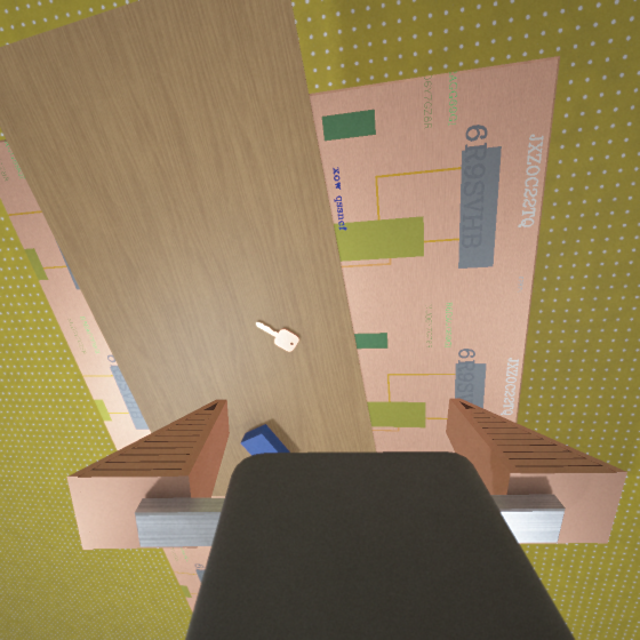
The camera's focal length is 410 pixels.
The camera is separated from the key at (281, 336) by 48.1 centimetres.
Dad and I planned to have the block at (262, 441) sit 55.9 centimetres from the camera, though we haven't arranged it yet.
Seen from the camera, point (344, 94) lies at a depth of 35.8 centimetres.
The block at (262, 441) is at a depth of 54.5 centimetres.
